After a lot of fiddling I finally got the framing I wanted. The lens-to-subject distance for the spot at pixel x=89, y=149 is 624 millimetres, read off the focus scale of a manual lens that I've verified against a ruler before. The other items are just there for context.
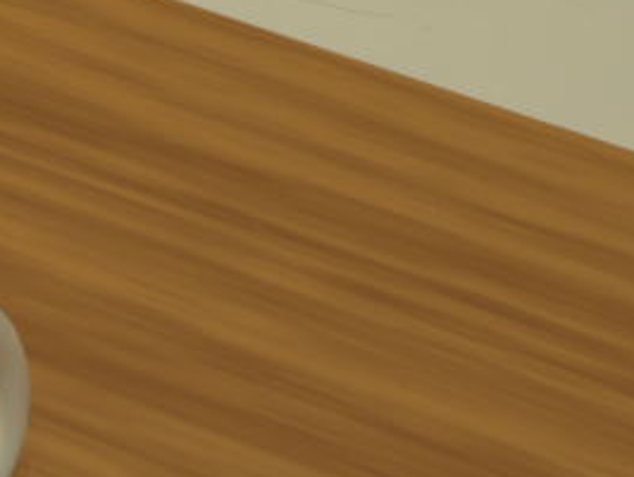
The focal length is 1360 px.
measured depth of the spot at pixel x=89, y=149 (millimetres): 624
